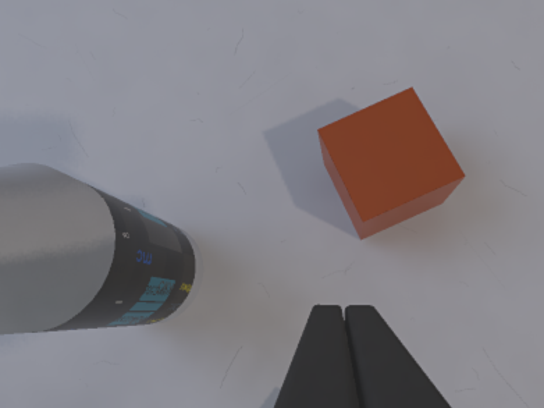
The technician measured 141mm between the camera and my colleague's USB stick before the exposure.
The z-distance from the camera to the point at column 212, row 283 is 281mm.
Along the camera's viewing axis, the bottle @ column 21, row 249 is 145mm out.
